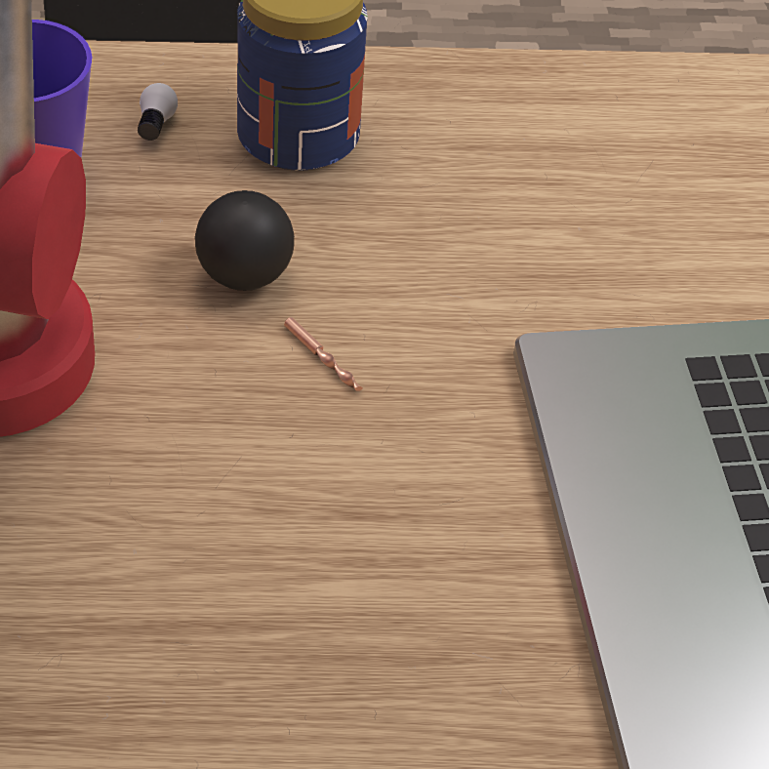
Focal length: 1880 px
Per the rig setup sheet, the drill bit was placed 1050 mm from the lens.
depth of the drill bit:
1050 mm.
